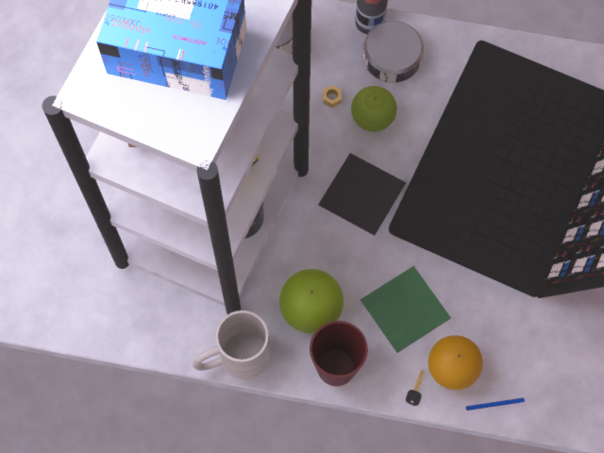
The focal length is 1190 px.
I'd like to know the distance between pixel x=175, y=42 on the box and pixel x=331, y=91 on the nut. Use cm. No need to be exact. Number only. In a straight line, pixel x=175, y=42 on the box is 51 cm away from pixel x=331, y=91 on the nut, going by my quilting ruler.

51

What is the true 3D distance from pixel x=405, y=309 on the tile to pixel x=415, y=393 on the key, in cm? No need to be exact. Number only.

10

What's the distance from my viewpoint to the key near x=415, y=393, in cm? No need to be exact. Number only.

129

